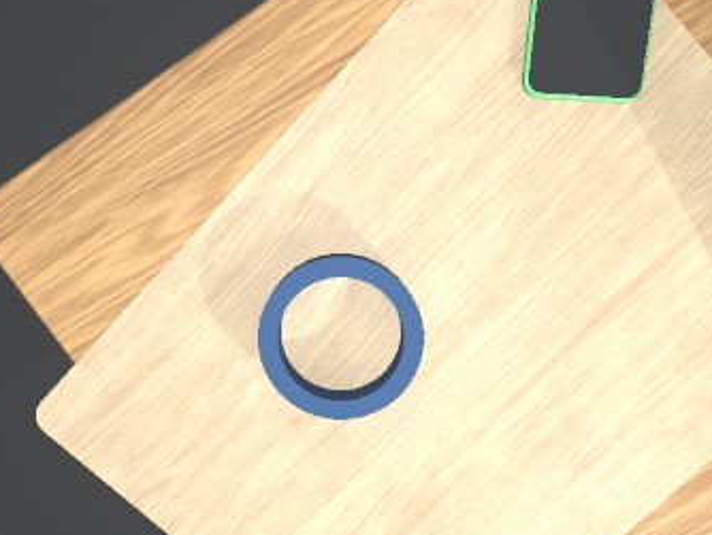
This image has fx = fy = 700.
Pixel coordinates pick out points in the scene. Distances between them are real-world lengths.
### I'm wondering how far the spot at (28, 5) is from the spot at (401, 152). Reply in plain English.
It's about 0.872 m.

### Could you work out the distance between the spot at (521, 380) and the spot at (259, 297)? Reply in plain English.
Close to 0.176 m.

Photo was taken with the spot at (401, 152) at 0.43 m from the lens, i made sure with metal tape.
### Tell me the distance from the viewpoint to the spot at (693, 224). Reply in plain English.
Depth: 0.439 m.

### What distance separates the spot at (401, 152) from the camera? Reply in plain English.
The camera is 0.43 m from the spot at (401, 152).

